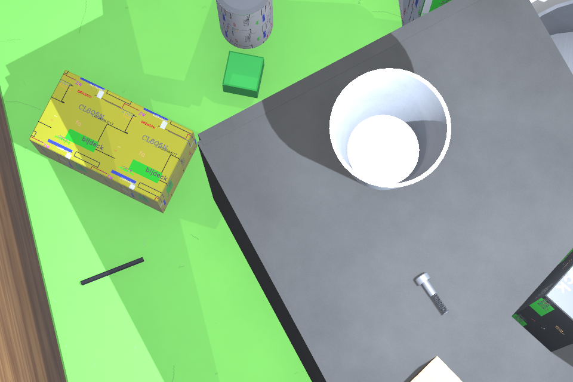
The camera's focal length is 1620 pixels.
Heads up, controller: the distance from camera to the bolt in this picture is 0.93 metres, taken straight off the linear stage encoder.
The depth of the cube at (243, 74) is 1.15 metres.
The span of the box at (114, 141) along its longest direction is 0.11 metres.
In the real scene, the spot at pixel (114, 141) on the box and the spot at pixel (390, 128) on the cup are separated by 0.24 metres, point to point.
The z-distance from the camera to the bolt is 0.93 metres.
